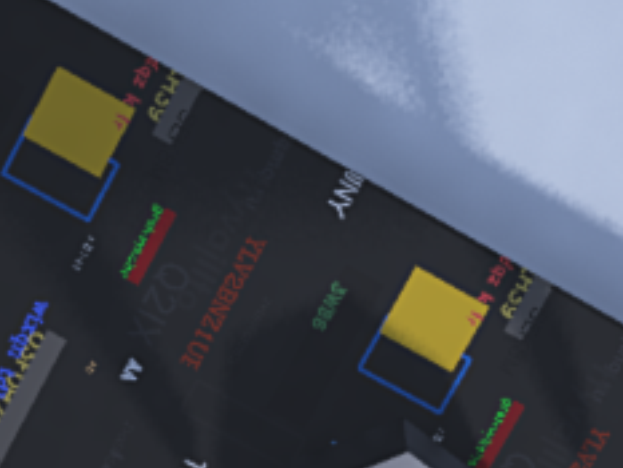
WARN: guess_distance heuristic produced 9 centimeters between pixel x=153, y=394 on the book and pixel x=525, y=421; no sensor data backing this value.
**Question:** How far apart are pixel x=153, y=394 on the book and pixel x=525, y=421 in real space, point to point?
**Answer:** 6.7 centimeters

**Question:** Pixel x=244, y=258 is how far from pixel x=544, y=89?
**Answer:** 7.2 centimeters

